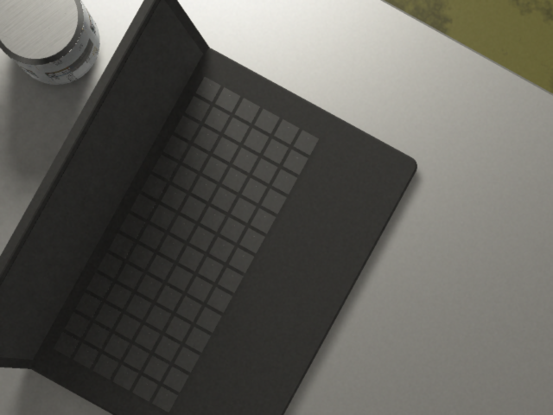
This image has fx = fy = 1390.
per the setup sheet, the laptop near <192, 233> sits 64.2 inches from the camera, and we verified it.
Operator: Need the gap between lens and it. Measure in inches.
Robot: 64.2 inches.
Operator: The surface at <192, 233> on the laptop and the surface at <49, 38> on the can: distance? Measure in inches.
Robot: 11.3 inches
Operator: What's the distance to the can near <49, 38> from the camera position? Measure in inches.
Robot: Depth: 59.4 inches.
